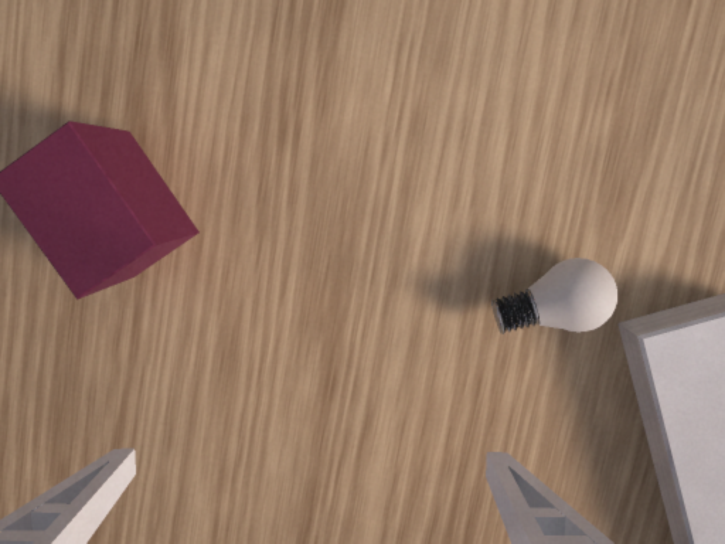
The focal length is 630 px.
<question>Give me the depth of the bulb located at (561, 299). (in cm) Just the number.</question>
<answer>19</answer>
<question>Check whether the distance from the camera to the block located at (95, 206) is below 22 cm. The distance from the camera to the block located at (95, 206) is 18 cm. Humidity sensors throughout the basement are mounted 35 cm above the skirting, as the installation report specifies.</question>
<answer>yes</answer>
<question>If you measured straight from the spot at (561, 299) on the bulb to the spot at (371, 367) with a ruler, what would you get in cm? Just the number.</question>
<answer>7</answer>
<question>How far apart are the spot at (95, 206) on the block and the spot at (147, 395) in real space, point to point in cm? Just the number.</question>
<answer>8</answer>
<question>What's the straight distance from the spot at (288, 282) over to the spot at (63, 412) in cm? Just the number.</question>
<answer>10</answer>
